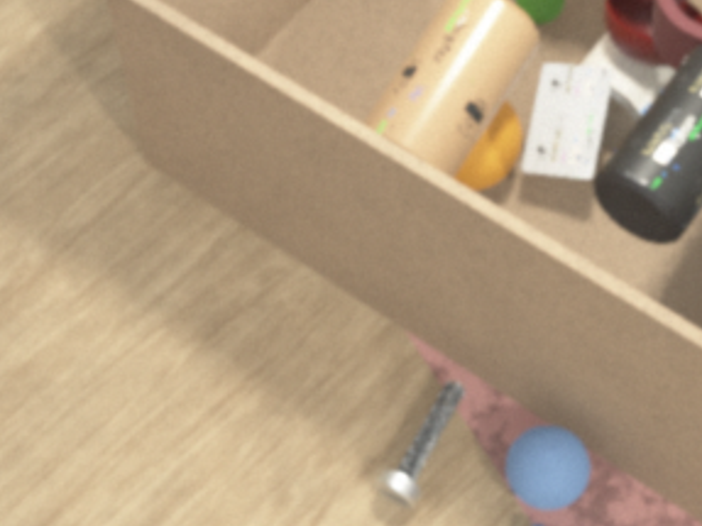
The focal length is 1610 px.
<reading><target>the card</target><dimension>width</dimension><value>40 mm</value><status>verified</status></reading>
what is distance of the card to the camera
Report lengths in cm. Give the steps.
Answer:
True span = 4.0 cm (from the question)
Edge pixels: (535, 114), (600, 127)
Span in pixels = sqrt((600 - 535)^2 + (127 - 114)^2) = 66 px
Distance from the camera = focal length * true span / span in pixels = 1610 * 4.0 / 66 = 97.6 cm
